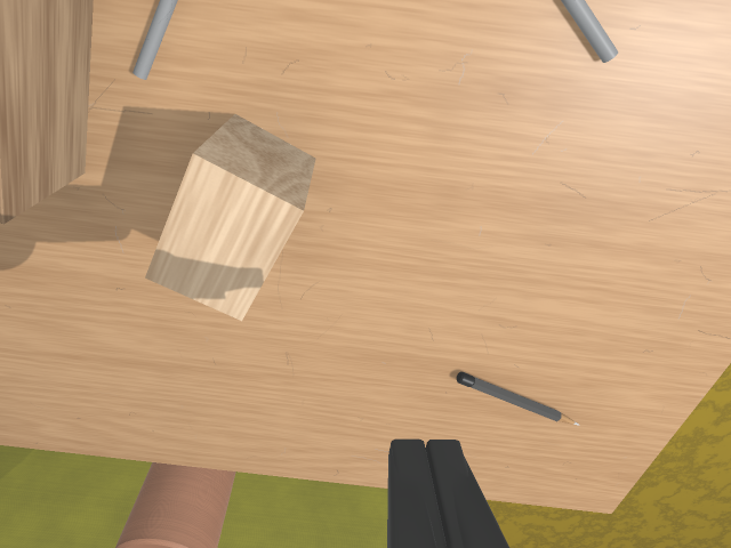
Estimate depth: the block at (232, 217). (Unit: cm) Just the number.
16.2

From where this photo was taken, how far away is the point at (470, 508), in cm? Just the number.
9.5

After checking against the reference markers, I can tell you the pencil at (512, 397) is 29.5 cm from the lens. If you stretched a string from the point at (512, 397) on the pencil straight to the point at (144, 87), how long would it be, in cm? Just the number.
27.5

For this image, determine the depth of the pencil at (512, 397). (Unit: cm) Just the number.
29.5

